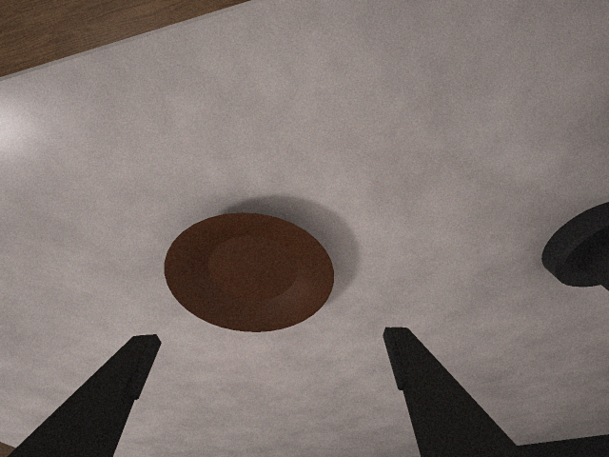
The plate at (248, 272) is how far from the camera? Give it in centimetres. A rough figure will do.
26 cm
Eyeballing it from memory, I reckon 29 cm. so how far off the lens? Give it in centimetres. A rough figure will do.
26 cm
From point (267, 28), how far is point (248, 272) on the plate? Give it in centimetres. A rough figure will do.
19 cm
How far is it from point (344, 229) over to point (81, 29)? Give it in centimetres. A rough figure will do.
91 cm
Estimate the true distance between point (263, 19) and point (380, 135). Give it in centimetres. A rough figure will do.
10 cm
